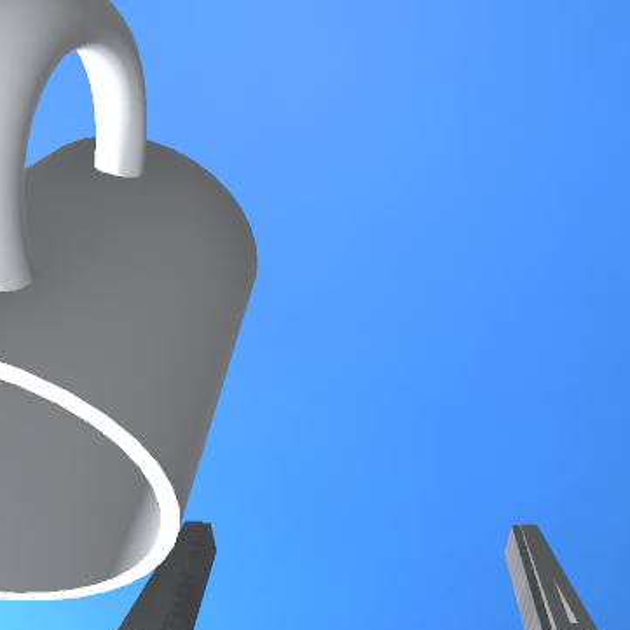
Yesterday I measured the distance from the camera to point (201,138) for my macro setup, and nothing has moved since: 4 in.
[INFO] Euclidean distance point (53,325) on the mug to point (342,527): 5.9 in
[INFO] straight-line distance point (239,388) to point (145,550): 2.8 in
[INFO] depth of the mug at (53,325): 2.2 in
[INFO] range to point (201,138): 4 in
